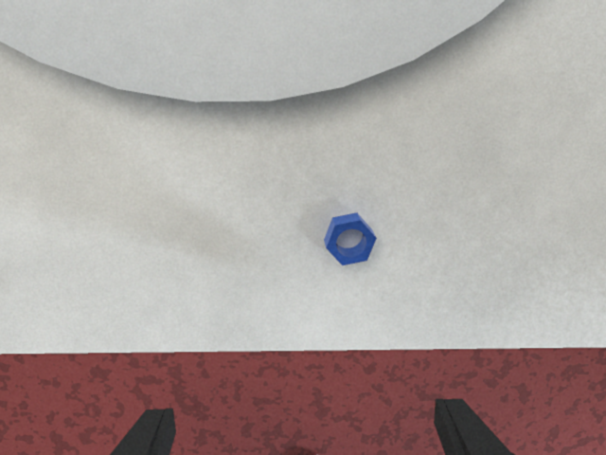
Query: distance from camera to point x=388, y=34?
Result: roughly 16.2 cm
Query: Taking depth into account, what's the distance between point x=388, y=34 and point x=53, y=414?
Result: roughly 19.5 cm
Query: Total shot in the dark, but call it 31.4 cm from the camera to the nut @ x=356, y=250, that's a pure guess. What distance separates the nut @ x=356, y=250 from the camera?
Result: roughly 19.8 cm
